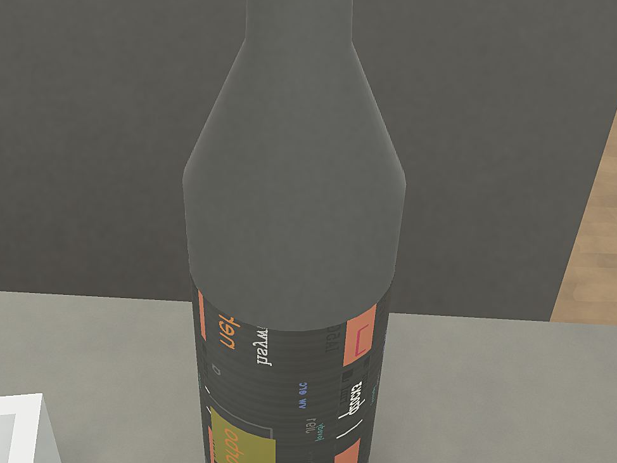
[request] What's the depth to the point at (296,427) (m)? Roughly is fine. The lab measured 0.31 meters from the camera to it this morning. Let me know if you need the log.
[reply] 0.31 meters
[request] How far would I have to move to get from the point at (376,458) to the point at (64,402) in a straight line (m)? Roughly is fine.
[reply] Roughly 0.16 meters
